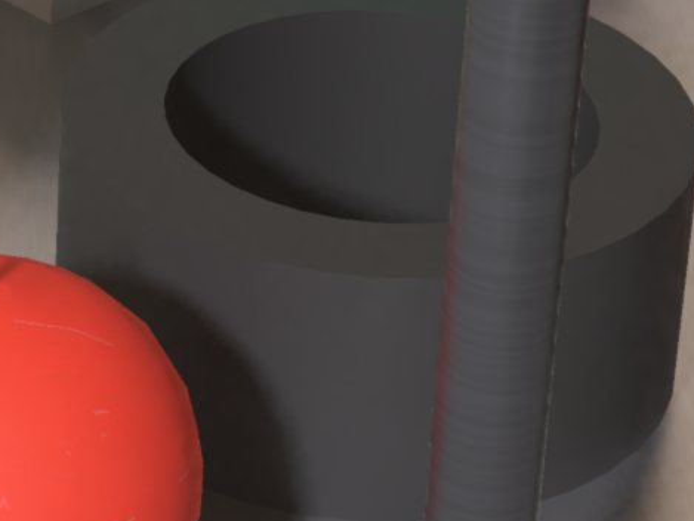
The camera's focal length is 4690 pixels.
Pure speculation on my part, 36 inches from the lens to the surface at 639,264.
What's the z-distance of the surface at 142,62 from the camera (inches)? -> 32.5
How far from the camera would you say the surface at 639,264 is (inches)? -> 31.2
